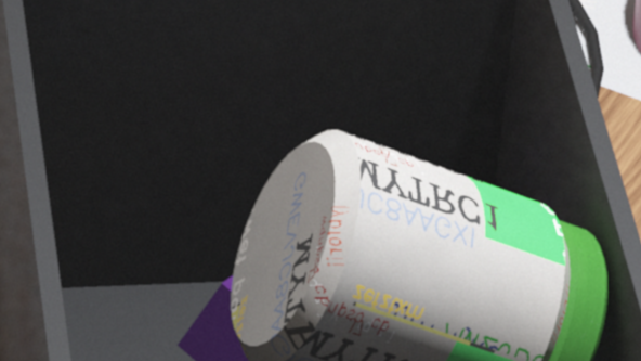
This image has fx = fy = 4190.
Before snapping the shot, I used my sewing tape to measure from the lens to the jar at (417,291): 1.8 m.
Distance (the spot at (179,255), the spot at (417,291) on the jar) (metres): 0.35
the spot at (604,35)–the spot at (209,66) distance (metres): 0.35
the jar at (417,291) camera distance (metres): 1.8
